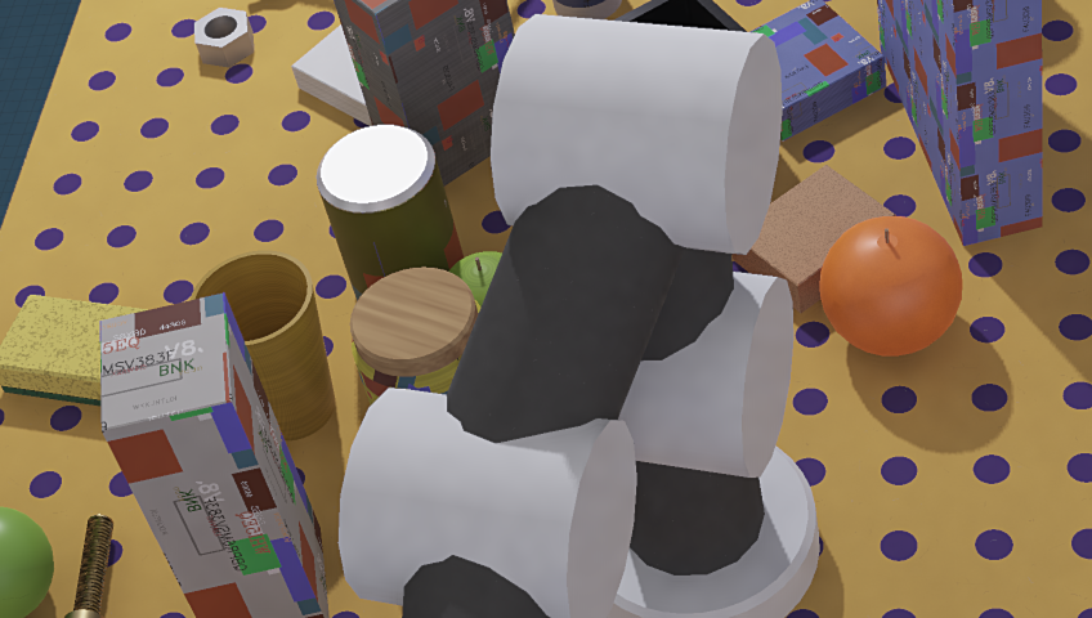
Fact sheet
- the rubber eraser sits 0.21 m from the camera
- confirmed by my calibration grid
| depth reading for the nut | 1.61 m. |
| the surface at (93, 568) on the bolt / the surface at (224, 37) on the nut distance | 0.46 m. |
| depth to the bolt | 1.32 m. |
